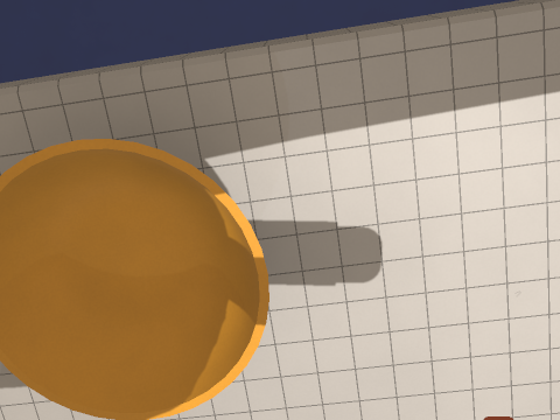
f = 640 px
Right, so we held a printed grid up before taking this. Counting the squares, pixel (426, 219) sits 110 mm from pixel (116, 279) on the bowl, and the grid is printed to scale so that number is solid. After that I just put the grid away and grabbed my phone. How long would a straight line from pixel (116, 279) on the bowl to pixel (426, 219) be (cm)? 11 cm.
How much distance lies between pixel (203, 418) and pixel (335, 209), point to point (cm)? ~9.9 cm.
